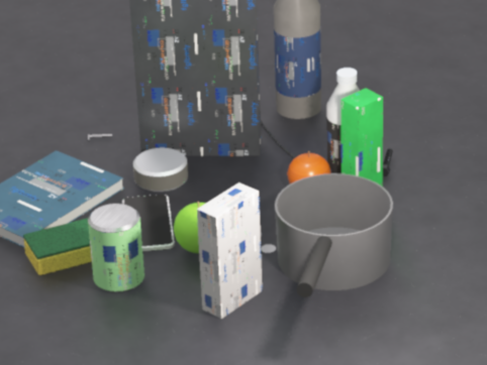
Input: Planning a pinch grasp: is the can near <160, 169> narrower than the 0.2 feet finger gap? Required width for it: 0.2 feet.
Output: no
